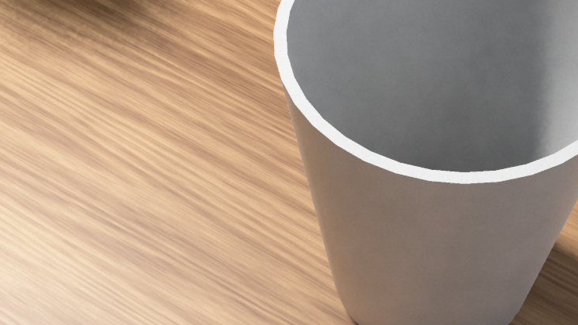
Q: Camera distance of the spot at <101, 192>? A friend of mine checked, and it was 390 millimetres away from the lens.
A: 390 millimetres
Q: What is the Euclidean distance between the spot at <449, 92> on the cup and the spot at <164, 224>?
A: Approx. 100 millimetres
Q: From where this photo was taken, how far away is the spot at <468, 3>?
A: Approx. 328 millimetres
